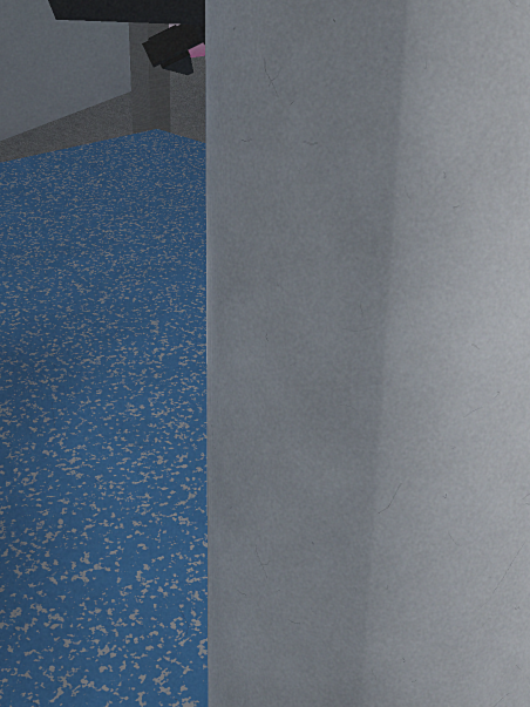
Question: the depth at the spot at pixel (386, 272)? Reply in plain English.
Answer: 13.1 cm or so.

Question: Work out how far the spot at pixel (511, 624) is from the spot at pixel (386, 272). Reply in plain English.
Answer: Approximately 7.7 cm.

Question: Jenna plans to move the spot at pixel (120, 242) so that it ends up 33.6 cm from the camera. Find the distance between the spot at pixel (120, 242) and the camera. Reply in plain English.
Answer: That's 105.4 cm.

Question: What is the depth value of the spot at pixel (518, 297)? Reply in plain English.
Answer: Close to 13.5 cm.

